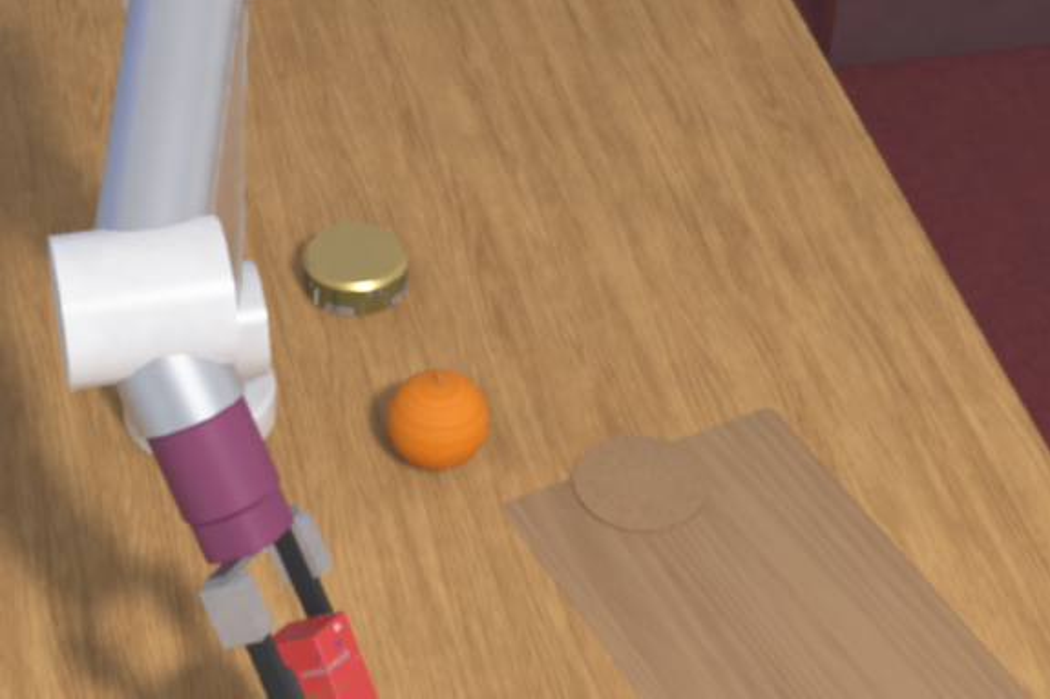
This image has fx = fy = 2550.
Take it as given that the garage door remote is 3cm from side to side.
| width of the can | 8cm |
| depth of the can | 203cm |
